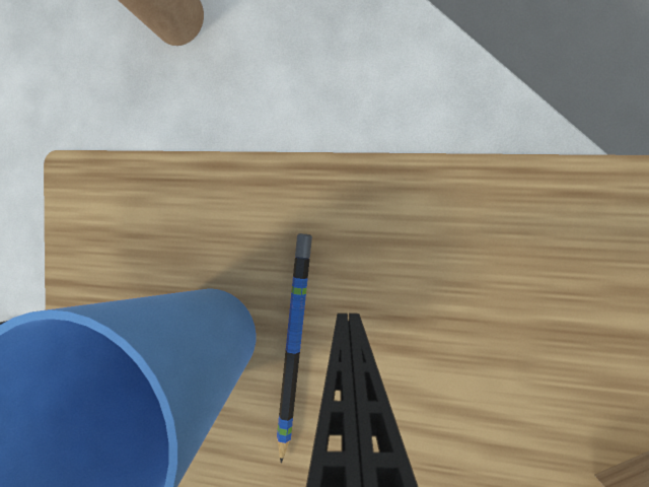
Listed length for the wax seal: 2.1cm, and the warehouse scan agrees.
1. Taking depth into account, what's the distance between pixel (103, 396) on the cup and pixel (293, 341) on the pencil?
10cm.
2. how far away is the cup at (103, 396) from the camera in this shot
15.6cm.
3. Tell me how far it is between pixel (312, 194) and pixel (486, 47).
65.7cm.
